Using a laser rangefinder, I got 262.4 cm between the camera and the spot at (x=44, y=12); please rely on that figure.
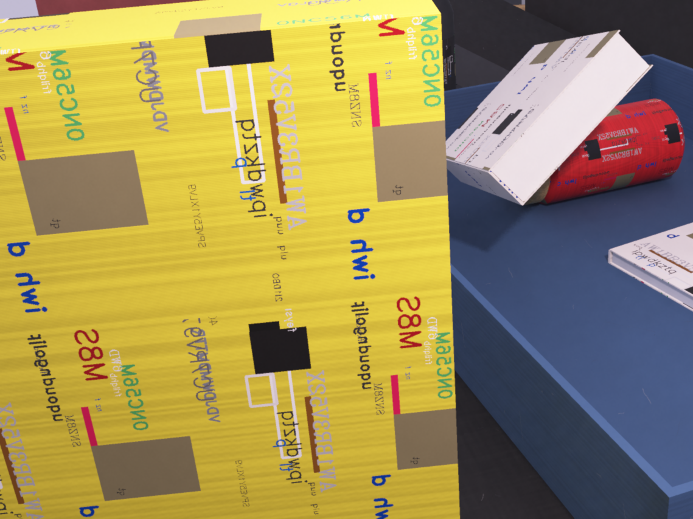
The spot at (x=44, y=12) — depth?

262.4 cm.

